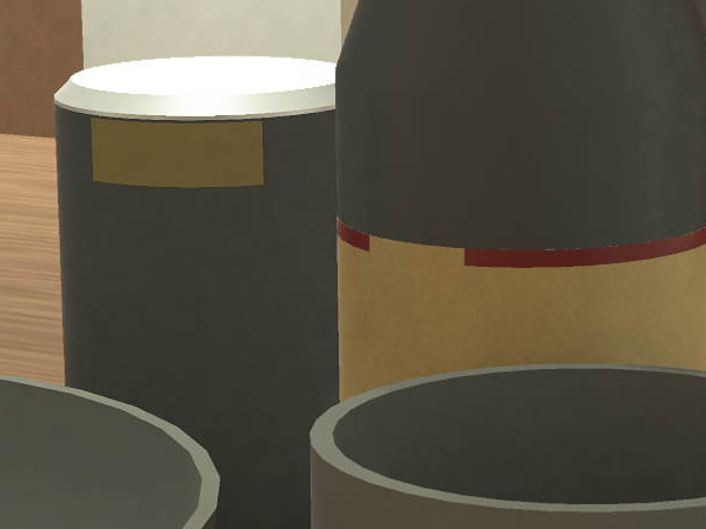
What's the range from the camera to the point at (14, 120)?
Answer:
4.512 meters
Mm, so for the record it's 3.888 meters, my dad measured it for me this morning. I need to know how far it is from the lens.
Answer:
3.888 meters
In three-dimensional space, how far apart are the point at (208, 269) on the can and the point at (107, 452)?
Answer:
0.097 meters
